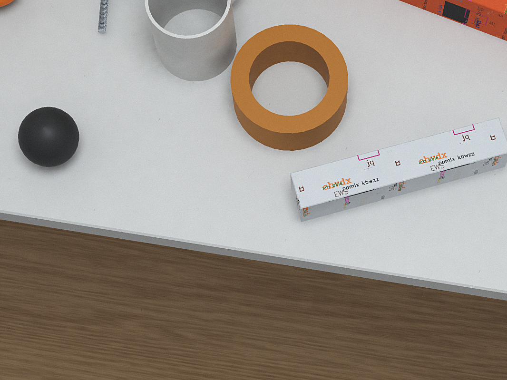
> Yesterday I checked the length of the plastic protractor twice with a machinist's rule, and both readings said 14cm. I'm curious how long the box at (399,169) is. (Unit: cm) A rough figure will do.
20
